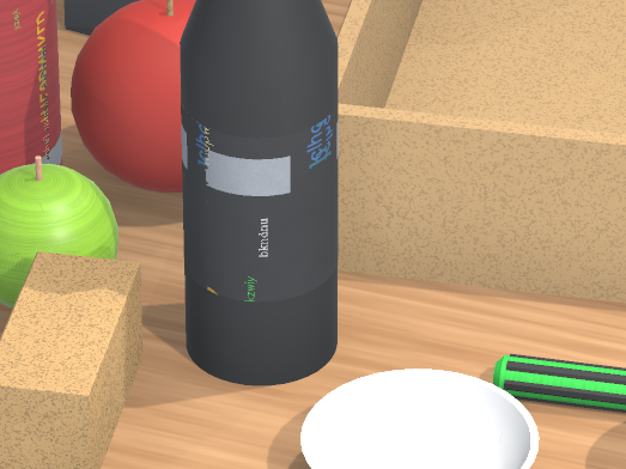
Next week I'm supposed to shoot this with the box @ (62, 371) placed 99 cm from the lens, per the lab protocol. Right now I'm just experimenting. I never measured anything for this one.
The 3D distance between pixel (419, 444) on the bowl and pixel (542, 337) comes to 9 cm.
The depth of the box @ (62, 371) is 170 cm.
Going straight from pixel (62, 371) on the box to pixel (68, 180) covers 12 cm.
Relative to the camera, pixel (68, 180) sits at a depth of 179 cm.
